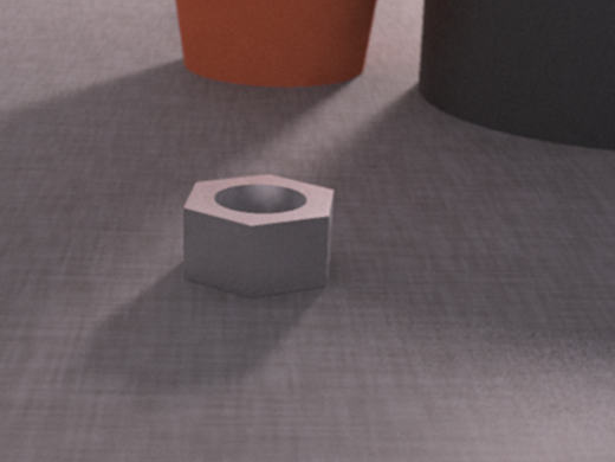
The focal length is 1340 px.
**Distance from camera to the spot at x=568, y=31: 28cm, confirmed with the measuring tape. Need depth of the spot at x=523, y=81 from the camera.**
29cm

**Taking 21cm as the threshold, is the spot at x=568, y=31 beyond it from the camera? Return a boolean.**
True

